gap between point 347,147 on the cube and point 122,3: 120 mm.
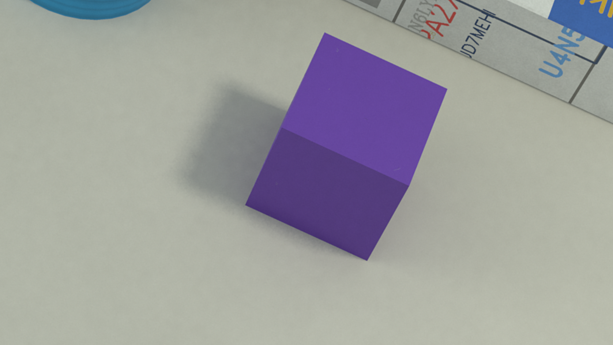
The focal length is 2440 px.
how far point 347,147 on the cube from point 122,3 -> 120 mm
